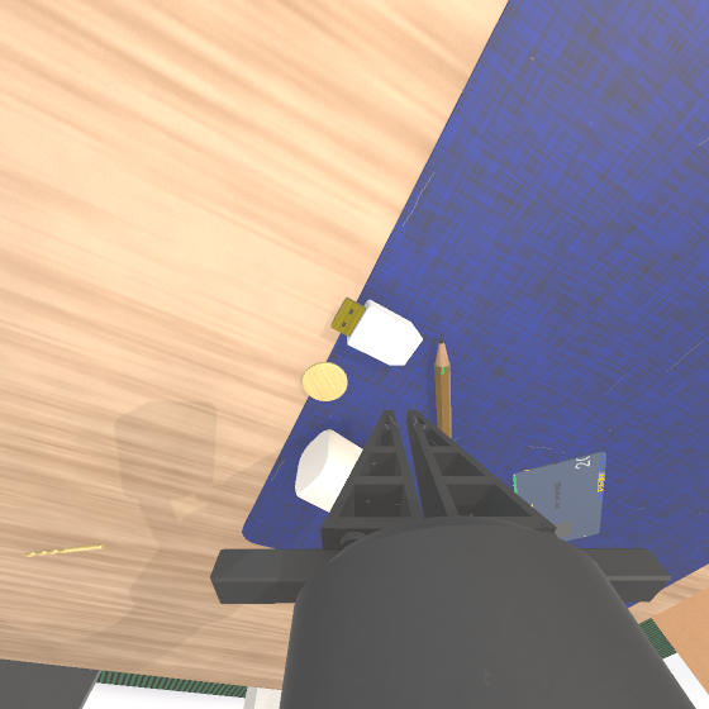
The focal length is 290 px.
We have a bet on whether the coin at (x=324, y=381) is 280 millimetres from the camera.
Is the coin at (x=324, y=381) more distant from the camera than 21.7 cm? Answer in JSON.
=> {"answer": false}
